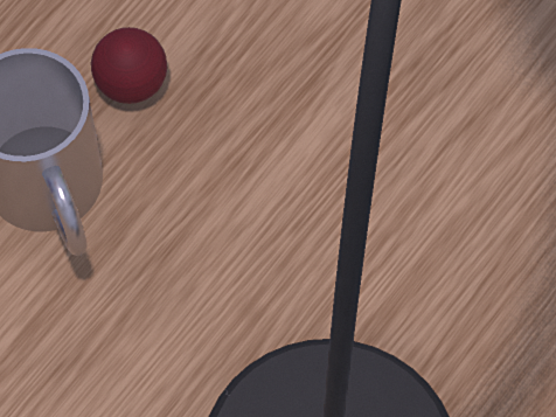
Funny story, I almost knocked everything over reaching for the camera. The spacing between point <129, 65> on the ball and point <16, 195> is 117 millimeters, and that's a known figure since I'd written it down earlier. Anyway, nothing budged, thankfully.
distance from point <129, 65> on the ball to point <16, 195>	117 millimeters.
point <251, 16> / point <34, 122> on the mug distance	168 millimeters.
